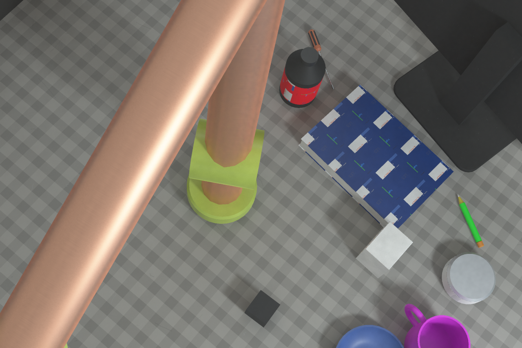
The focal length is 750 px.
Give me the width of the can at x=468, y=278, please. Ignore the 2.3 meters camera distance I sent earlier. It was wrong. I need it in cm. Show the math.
Distance ~ 127.5 cm
Opposite edges: (446, 291), (490, 265)
Size in the image = sqrt((490 - 446)**2 + (291 - 265)**2) = 51 px
Physical size = distance * size in the image / focal length = 127.5 * 51 / 750 = 8.7 cm
